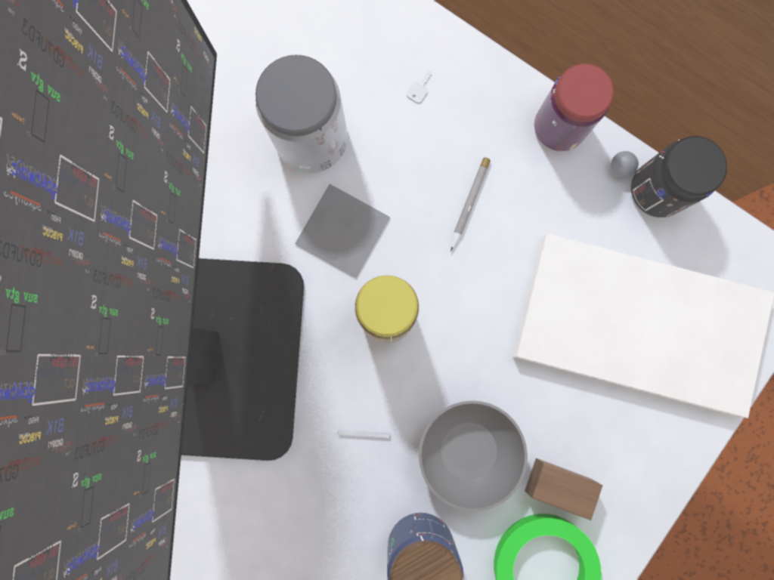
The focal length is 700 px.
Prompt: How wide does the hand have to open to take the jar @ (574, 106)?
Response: 0.058 m

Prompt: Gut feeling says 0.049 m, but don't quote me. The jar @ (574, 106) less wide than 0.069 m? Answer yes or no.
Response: yes

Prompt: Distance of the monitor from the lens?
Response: 0.472 m

